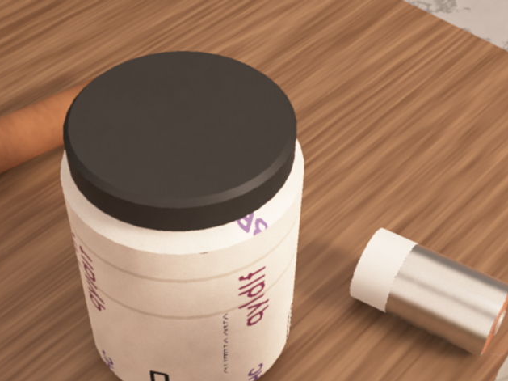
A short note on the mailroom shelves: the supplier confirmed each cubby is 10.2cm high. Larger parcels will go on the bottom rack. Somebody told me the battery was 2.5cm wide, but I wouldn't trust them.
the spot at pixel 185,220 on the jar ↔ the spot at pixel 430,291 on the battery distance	13cm
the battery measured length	6.3cm
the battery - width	3.2cm
